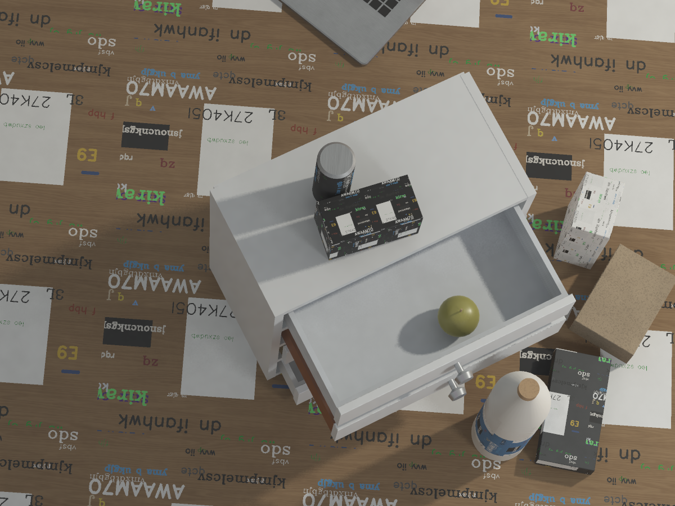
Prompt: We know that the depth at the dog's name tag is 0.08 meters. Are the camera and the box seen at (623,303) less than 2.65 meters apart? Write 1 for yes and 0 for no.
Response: 0

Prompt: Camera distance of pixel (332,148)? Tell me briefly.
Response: 2.78 meters from the camera.

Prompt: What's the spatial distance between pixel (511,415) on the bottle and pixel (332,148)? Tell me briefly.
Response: About 0.49 meters, straight-line.

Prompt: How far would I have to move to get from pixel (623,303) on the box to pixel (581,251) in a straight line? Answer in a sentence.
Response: It comes to 0.11 meters.

